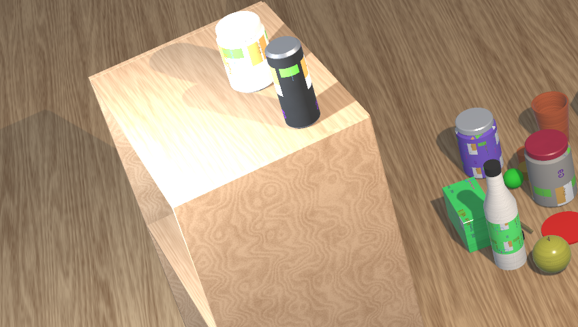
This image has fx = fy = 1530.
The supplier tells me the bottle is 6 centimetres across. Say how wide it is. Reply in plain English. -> 6 centimetres wide.
